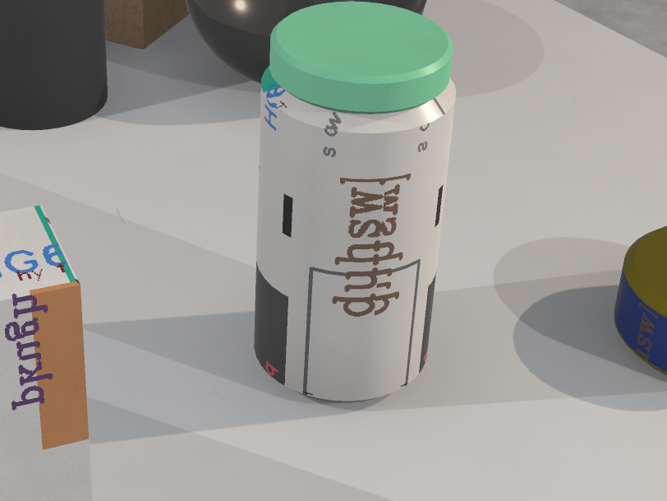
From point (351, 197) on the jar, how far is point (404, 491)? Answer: It comes to 11.3 centimetres.
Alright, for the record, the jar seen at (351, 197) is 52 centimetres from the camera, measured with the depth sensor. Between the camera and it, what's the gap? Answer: 52 centimetres, going by the figure you gave.
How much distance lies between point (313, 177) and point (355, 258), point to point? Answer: It comes to 3.7 centimetres.
